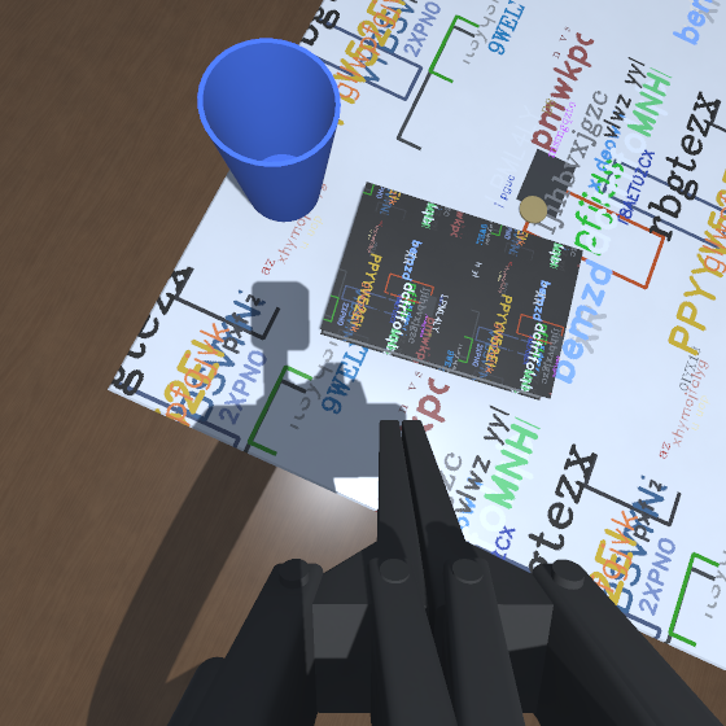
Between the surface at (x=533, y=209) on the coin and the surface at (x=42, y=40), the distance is 133 cm.
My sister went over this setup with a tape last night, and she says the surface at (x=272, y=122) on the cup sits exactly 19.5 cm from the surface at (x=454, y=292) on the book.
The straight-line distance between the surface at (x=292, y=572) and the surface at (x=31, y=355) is 127.7 cm.
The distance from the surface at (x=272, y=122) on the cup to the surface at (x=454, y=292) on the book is 19.5 cm.
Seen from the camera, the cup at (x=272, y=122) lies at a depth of 36.1 cm.
